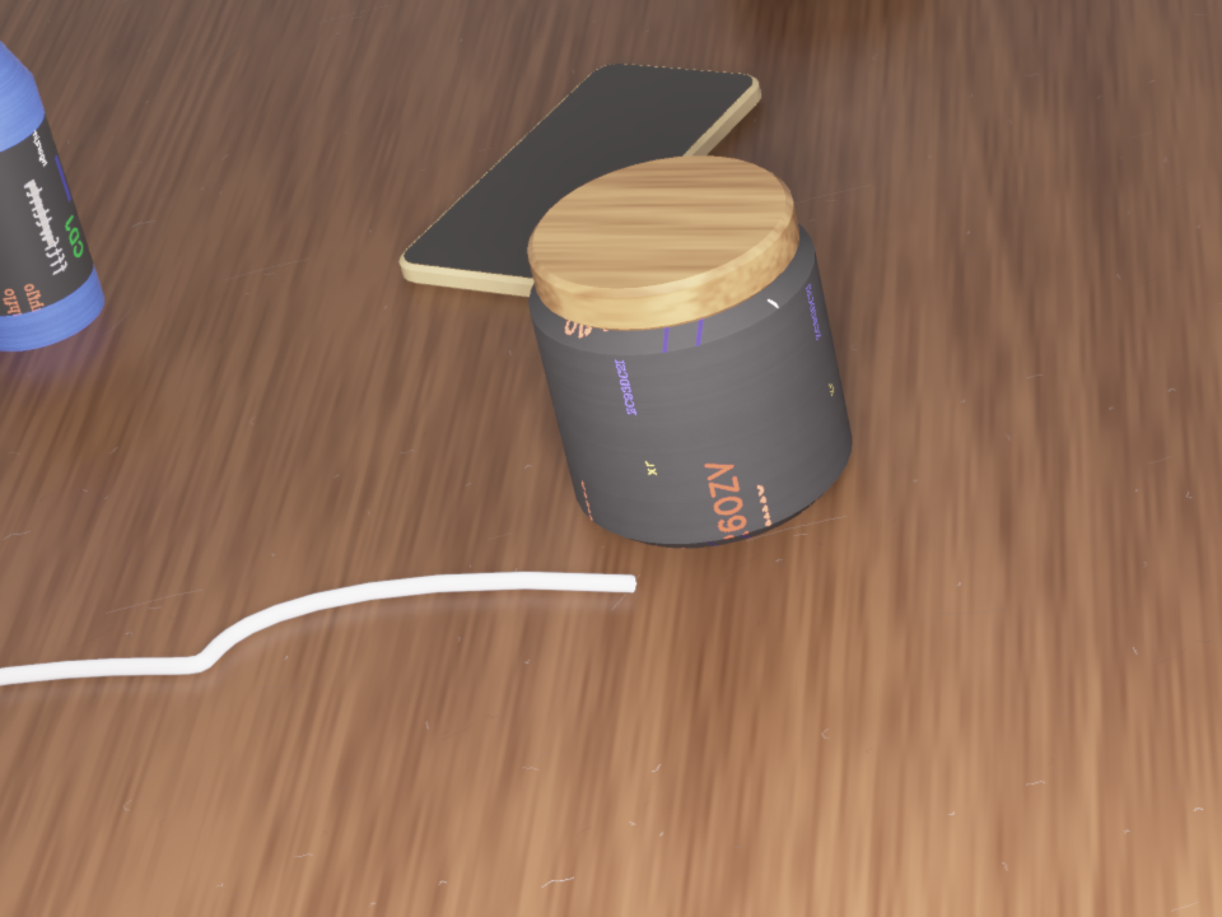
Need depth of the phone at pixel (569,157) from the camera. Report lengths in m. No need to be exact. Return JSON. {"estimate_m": 1.34}
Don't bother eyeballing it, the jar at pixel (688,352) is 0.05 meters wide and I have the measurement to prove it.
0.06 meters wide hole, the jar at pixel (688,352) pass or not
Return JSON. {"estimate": true}
